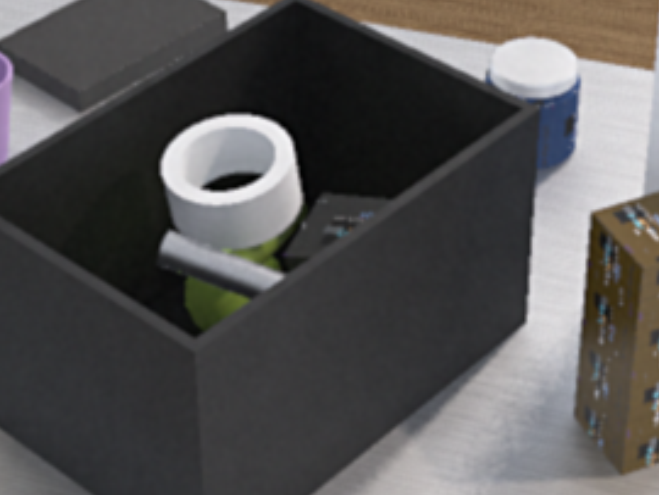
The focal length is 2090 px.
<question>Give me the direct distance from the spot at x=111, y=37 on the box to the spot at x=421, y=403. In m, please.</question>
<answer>0.58</answer>
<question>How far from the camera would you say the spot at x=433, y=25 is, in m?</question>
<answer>3.83</answer>
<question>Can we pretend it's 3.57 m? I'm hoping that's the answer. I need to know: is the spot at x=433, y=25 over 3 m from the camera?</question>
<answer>Yes.</answer>
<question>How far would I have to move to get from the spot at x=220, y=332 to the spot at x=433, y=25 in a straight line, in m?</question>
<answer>2.47</answer>
